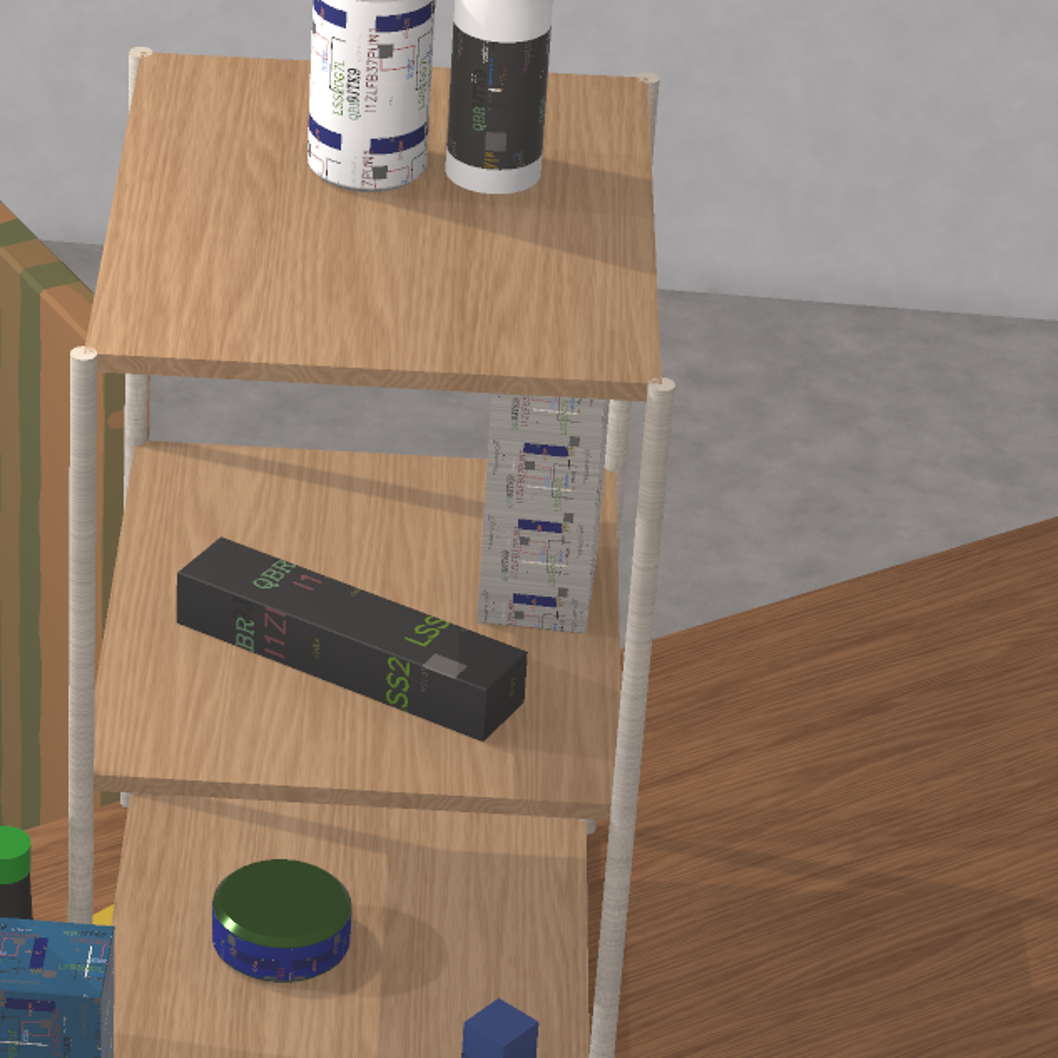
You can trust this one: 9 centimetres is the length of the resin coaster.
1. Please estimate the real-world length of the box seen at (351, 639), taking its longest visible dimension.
Around 21 centimetres.
